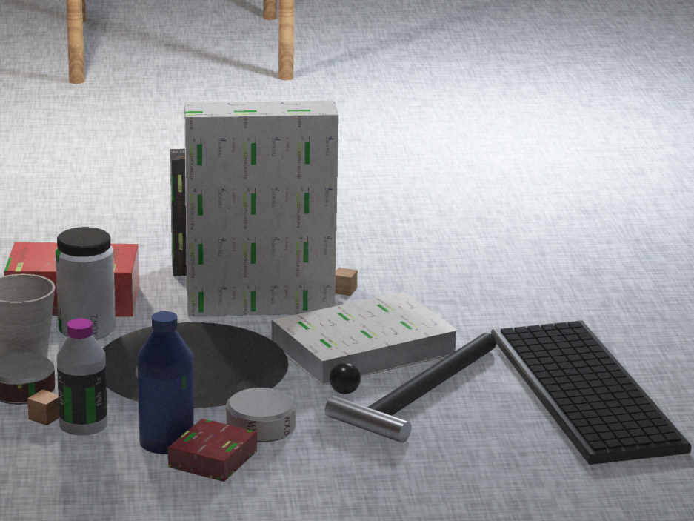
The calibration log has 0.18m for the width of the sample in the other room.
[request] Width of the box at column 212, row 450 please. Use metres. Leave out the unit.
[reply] 0.09
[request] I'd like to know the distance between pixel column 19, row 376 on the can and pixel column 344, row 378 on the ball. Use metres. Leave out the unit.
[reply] 0.4
